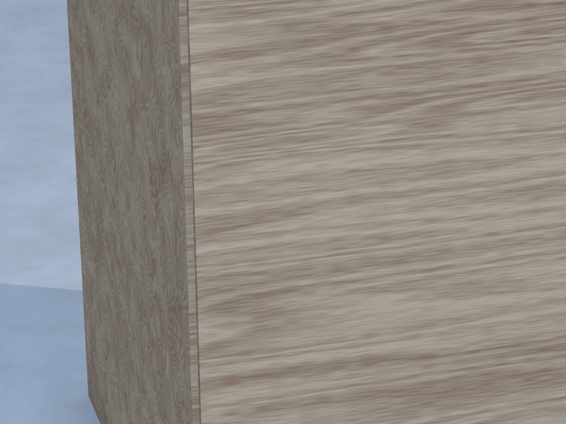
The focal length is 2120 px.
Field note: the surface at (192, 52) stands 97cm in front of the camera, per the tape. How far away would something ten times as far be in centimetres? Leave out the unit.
970
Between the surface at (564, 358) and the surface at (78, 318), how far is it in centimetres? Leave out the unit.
47.8
